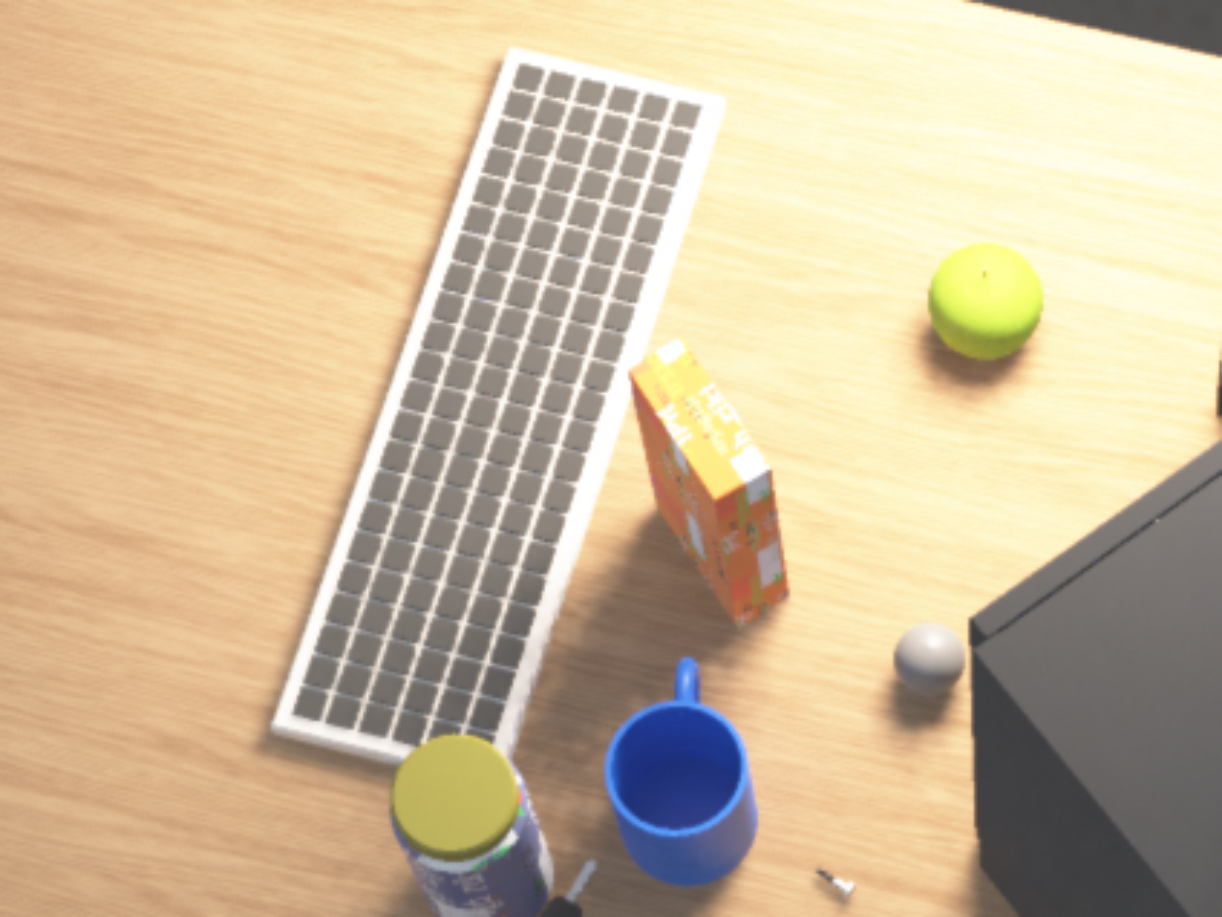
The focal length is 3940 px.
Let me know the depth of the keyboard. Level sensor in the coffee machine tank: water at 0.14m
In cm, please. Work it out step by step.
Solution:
Real span ≈ 12.9 cm
Edge pixels: (393, 381), (609, 453)
Apparent span = √((609 - 393)² + (453 - 381)²) = 228 px
Distance from the camera = focal length · real span / apparent span = 3940 · 12.9 / 228 = 222.9 cm
